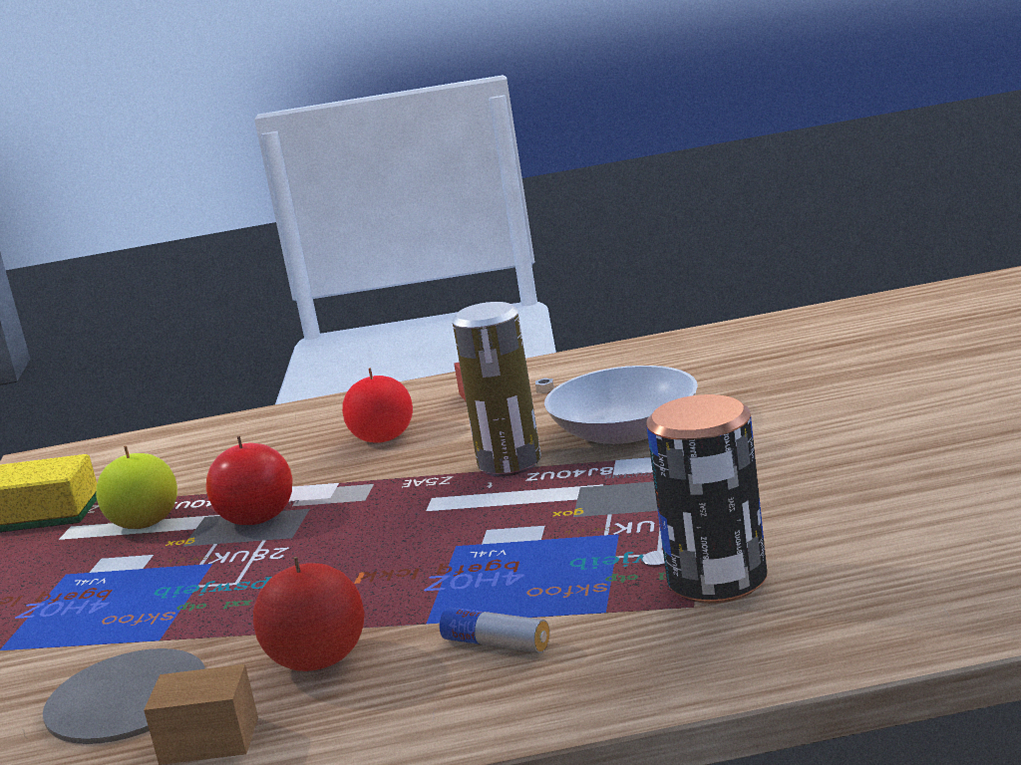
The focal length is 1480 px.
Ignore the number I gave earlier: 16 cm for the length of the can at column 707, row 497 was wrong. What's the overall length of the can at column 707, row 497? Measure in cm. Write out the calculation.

Depth: about 95.1 cm
Edge pixels: (696, 396), (719, 602)
Span in the image = sqrt((719 - 696)^2 + (602 - 396)^2) = 207 px
True span = depth * span in the image / focal length = 95.1 * 207 / 1480 = 13.3 cm
